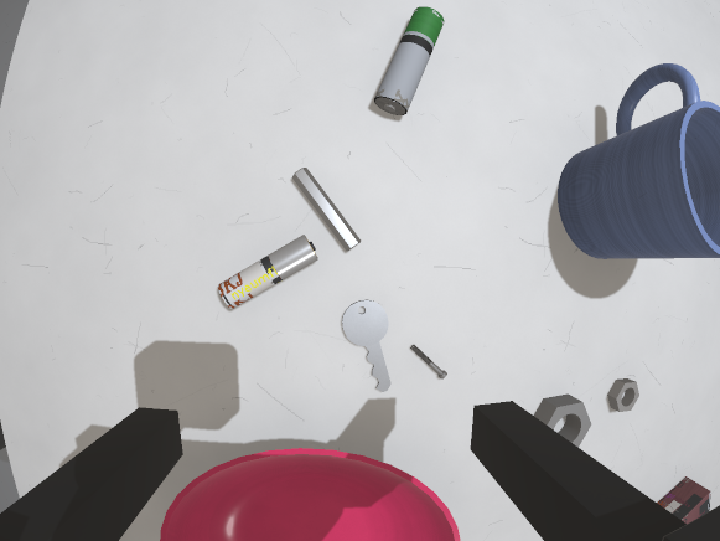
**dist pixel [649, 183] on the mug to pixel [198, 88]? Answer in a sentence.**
Measured in 3D, the distance from pixel [649, 183] on the mug to pixel [198, 88] is 0.228 m.

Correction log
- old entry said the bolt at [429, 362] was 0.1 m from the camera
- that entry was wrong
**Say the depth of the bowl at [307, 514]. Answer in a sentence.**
The range from the camera to the bowl at [307, 514] is 0.201 m.

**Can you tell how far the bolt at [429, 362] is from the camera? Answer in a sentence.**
The camera depth at the bolt at [429, 362] is 0.205 m.

